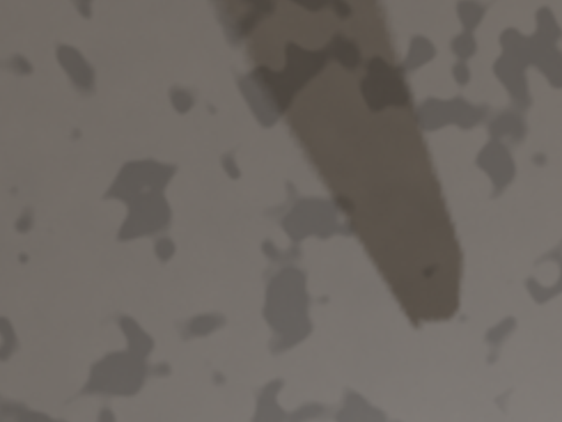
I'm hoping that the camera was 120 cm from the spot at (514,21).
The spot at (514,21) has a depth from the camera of 14 cm.
